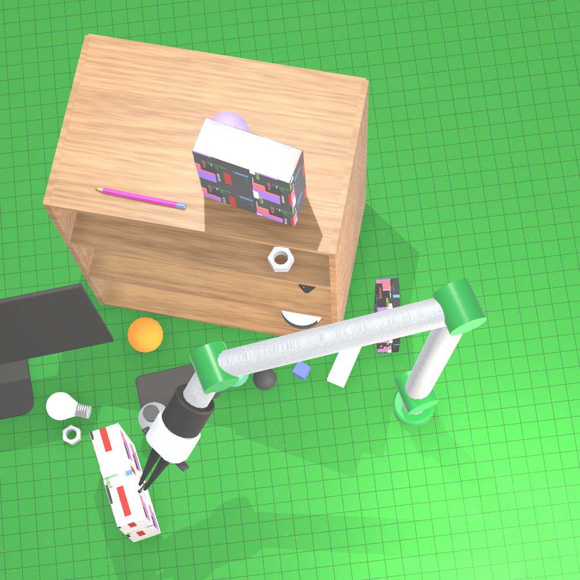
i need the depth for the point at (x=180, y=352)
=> It's 2.94 m away.
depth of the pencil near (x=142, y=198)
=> It's about 2.4 m away.
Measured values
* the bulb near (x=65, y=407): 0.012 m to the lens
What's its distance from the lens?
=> 0.012 m can't be right. It looks like about 2.87 m.
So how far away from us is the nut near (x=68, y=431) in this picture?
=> Close to 2.89 m.
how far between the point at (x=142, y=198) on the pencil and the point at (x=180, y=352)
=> Just about 0.6 m.
